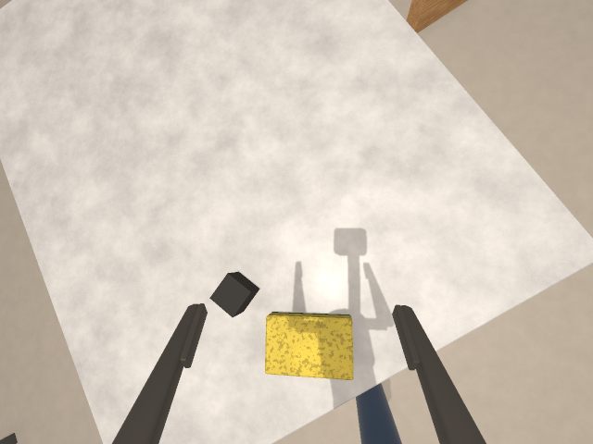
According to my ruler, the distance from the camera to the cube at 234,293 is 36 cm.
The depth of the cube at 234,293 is 36 cm.
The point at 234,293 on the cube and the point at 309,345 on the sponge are 12.1 cm apart.
